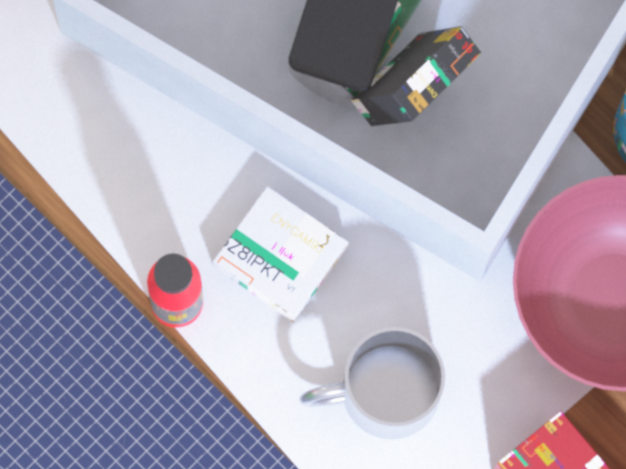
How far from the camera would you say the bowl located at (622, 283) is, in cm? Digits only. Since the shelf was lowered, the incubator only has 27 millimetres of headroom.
276
